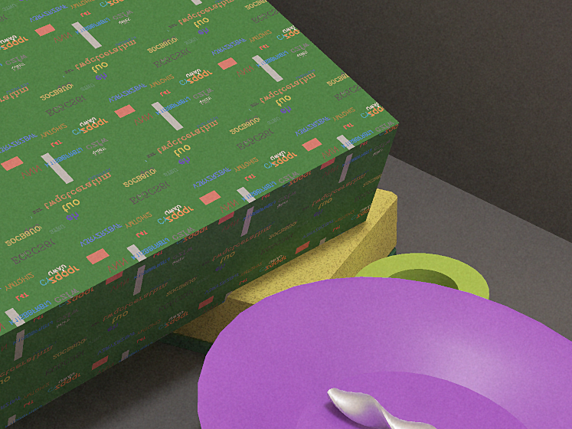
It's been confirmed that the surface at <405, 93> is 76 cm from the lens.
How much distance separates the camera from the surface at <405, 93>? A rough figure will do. 76 cm
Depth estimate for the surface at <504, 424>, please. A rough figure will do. 58 cm
